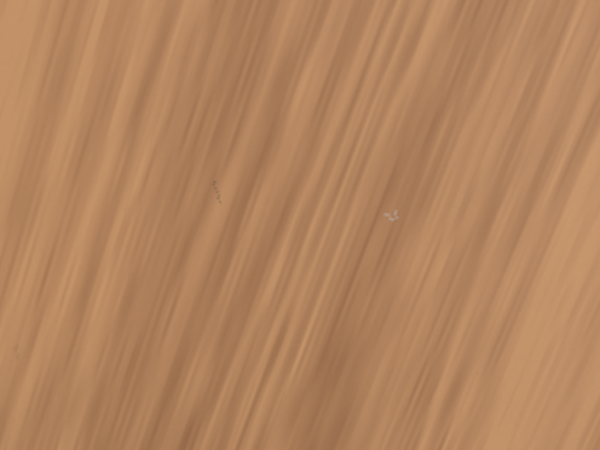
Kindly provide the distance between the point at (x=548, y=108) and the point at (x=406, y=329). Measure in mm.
approx 47 millimetres
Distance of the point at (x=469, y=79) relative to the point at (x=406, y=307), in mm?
It's about 43 millimetres.
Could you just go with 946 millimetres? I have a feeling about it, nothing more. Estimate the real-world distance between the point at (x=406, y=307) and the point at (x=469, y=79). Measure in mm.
They're about 43 millimetres apart.
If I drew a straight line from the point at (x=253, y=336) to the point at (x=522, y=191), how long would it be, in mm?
Close to 55 millimetres.
